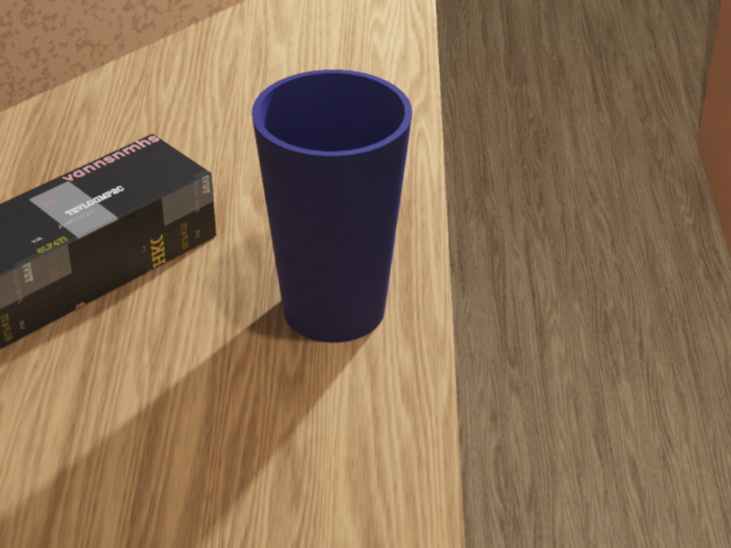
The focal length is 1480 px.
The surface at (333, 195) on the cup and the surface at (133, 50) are 30cm apart.
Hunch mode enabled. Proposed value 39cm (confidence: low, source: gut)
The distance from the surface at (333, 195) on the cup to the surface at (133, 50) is 30cm.
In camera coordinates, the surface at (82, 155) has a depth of 76cm.
